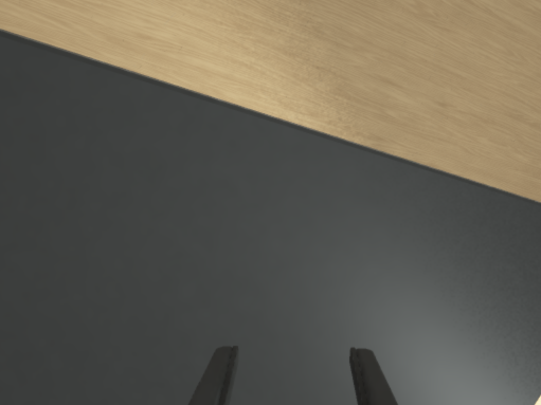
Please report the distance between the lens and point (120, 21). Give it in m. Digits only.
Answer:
0.642
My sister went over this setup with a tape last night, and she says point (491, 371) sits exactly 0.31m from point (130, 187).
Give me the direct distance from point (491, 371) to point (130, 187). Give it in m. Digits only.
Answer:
0.31
